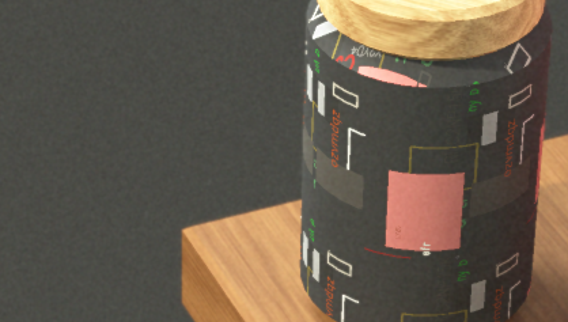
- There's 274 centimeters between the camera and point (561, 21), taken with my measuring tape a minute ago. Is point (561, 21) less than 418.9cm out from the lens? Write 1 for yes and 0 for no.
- 1
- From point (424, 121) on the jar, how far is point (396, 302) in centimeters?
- ~7.5cm
